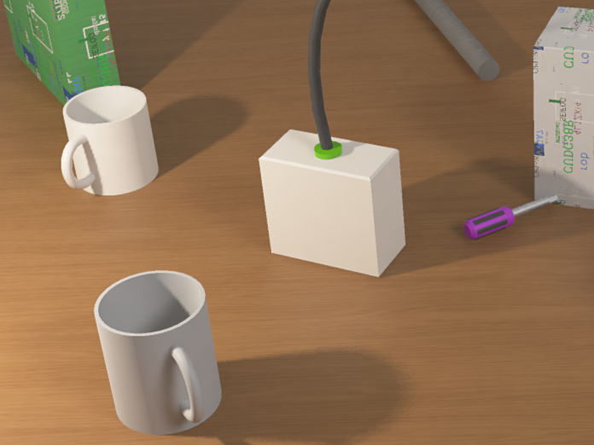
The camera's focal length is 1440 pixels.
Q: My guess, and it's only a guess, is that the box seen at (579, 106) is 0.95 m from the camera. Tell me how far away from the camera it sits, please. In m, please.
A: The depth of the box seen at (579, 106) is 1.286 m.
